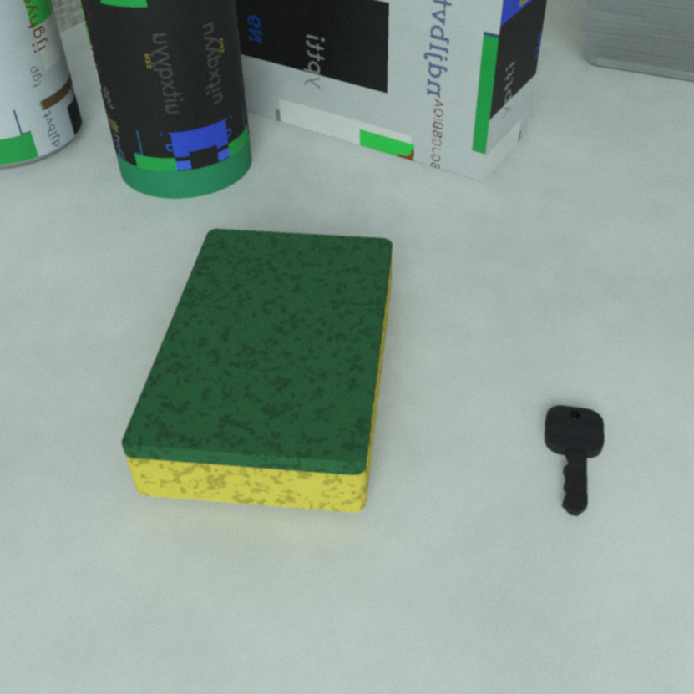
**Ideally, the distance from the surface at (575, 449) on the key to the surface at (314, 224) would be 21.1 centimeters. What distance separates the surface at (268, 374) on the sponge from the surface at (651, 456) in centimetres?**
13.1 centimeters

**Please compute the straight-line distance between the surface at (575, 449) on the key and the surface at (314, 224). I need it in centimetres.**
16.5 centimeters

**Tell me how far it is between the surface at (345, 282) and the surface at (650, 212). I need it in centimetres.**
16.6 centimeters

